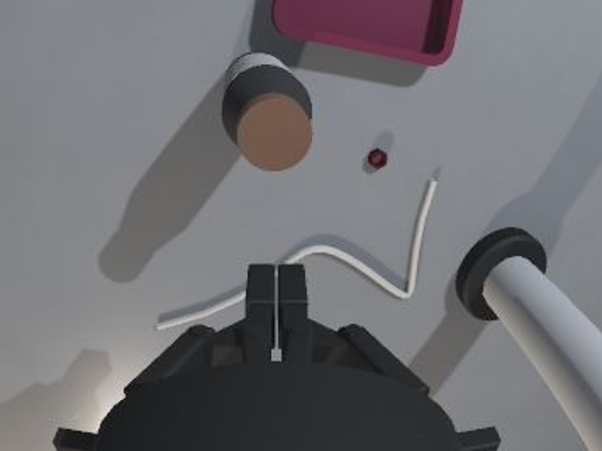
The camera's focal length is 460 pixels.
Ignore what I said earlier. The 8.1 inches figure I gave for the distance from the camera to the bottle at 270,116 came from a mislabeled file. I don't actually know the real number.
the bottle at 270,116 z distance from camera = 6.9 inches
